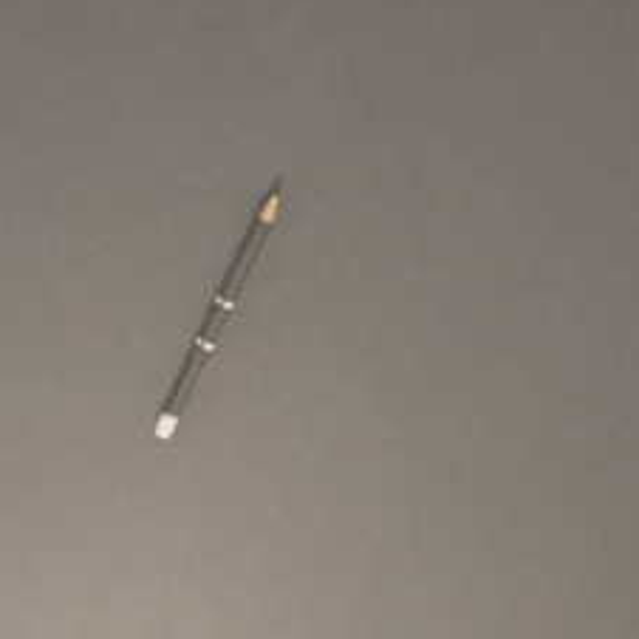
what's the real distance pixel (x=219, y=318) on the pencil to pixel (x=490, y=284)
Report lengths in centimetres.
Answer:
10.7 cm.
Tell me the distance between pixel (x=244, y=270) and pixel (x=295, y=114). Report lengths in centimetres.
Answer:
5.7 cm.
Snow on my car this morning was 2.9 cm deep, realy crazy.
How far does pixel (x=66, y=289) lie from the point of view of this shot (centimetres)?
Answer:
34.2 cm.
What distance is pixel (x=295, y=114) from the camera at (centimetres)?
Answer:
33.1 cm.
